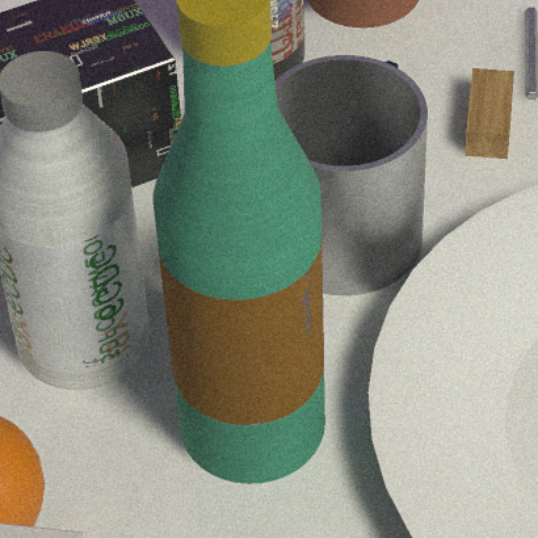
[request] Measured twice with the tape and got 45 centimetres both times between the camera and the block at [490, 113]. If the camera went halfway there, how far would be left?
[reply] 22.5 centimetres
